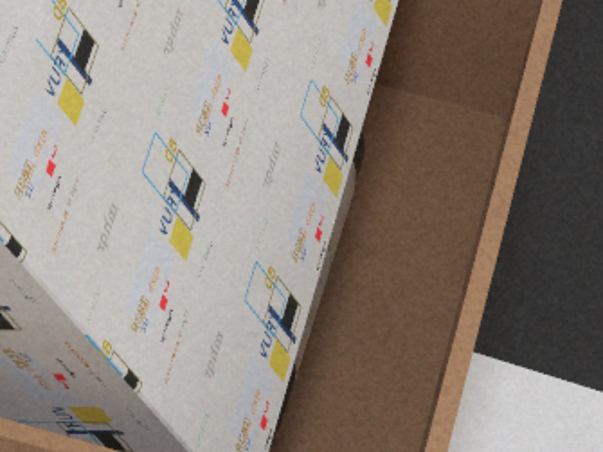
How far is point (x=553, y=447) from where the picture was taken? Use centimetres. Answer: Roughly 92.2 cm from the viewpoint.
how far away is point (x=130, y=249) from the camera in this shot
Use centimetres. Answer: Close to 75 cm.
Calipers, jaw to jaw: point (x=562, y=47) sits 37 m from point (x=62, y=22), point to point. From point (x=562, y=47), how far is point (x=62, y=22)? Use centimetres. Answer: That 37 m doesn't fit this picture. I'd estimate 37 cm.
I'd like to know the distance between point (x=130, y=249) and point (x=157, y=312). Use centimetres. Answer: They're about 2.1 cm apart.
